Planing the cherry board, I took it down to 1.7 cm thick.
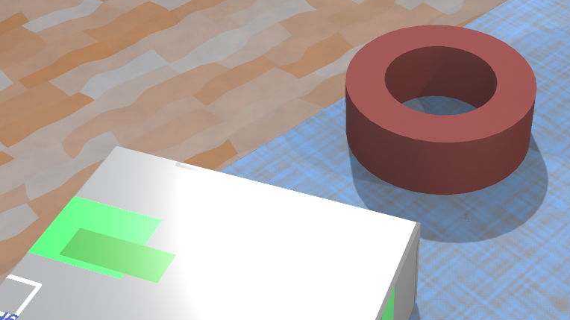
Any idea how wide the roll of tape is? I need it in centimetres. 5.2 cm
